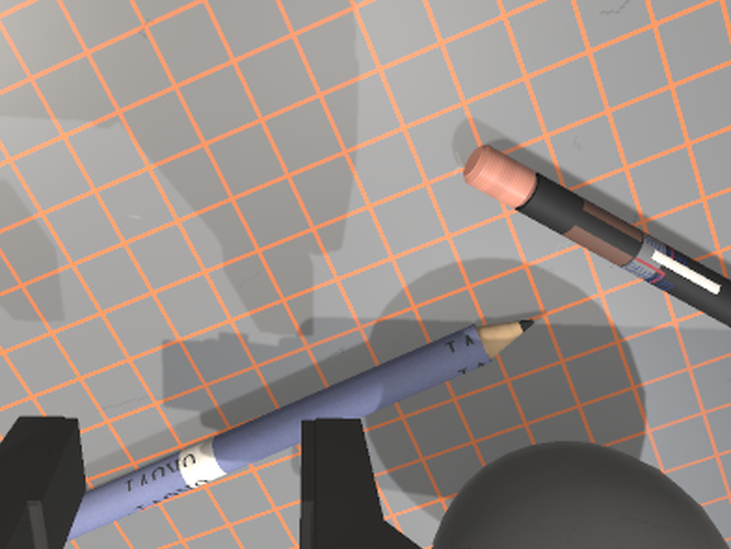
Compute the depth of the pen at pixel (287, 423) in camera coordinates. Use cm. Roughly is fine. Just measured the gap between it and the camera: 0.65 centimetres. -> I think there's been a mix-up: it looks like 15 centimetres, not 0.65 centimetres.
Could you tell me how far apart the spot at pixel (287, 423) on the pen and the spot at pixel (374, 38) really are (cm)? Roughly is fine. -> 8 centimetres
